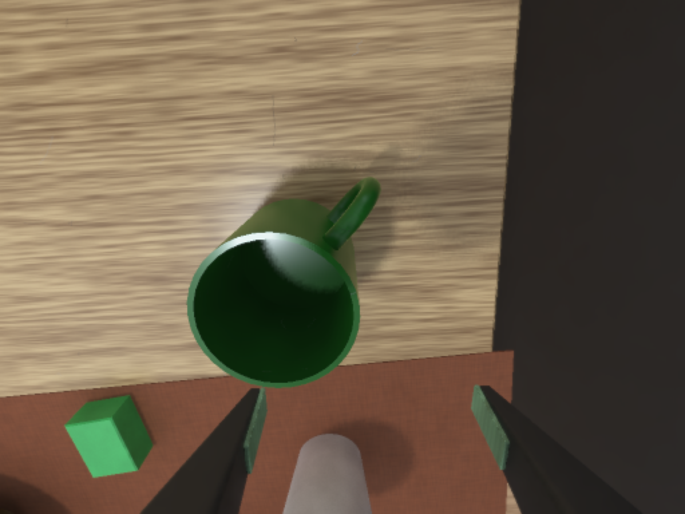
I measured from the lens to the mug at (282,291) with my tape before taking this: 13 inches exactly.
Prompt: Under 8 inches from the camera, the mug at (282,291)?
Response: no

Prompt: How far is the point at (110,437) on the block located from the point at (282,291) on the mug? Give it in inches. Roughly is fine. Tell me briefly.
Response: Straight line: 9 inches.

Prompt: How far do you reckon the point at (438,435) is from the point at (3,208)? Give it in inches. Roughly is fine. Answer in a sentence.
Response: It comes to 18 inches.

